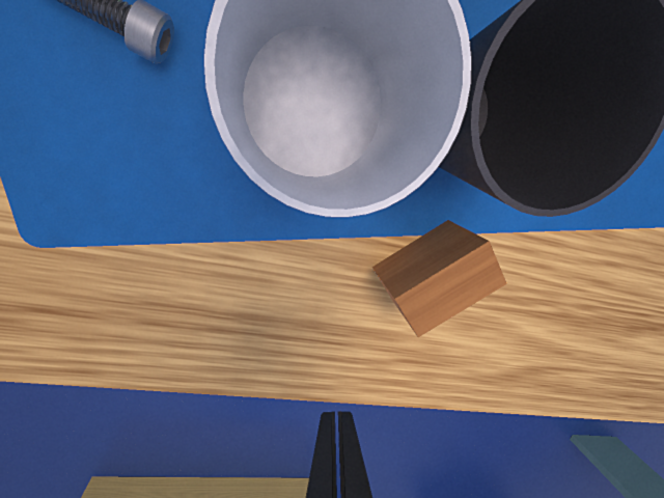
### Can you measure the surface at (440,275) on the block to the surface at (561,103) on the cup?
around 11.2 centimetres

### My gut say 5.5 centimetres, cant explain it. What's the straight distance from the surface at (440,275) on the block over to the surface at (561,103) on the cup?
around 11.2 centimetres

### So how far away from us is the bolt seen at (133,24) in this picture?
around 15.5 centimetres

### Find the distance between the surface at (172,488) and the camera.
around 119.5 centimetres

